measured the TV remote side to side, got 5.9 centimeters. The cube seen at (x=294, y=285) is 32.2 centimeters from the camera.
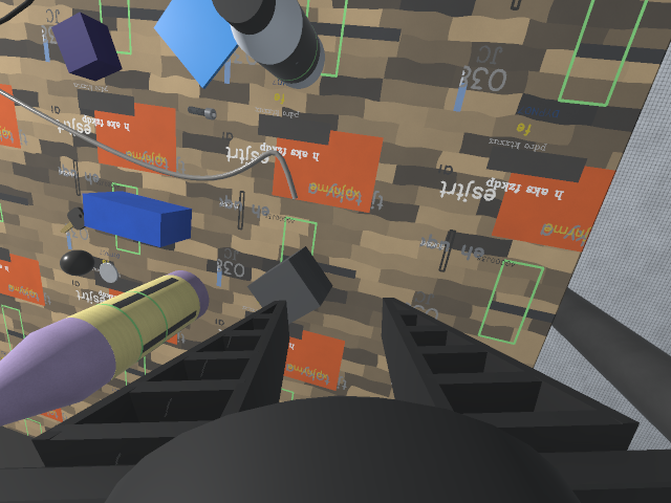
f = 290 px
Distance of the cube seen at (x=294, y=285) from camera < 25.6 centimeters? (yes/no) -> no
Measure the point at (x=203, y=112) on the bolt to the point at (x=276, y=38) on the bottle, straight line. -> 16.6 centimeters
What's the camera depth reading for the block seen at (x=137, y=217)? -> 35.3 centimeters
